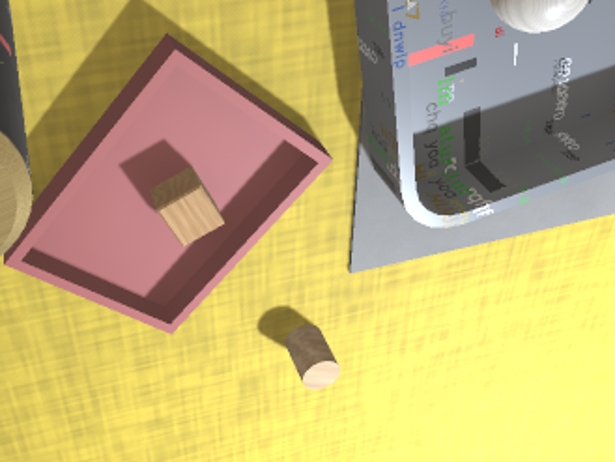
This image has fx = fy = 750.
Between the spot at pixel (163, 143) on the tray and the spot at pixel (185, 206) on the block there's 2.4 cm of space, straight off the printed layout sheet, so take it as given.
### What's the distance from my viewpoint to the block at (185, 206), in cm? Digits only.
26.4

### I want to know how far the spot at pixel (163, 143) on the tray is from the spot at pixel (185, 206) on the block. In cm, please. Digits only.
2.4

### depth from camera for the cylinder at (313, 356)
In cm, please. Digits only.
33.5

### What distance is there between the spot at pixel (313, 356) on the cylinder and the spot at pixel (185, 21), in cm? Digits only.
16.2

